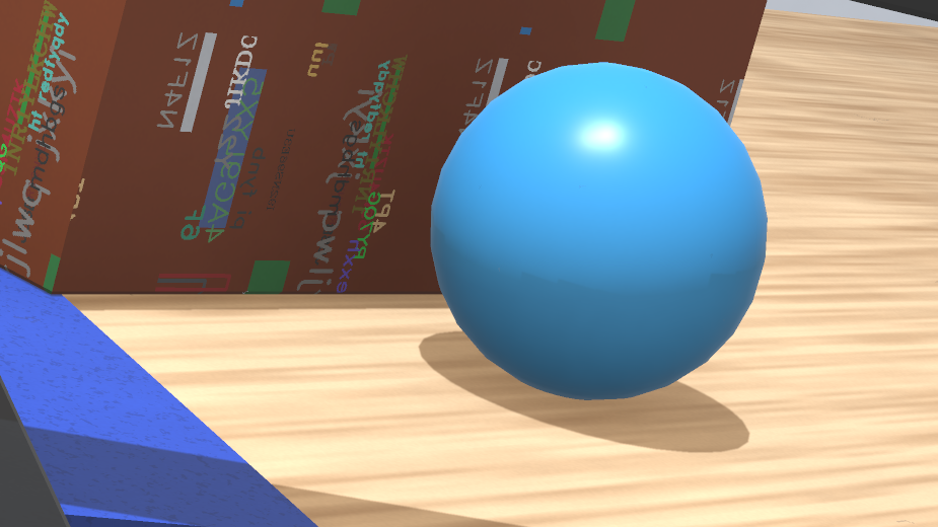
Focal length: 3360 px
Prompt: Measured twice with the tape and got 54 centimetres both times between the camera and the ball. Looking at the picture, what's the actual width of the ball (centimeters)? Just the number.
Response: 5.6

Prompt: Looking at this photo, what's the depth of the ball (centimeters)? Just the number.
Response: 54

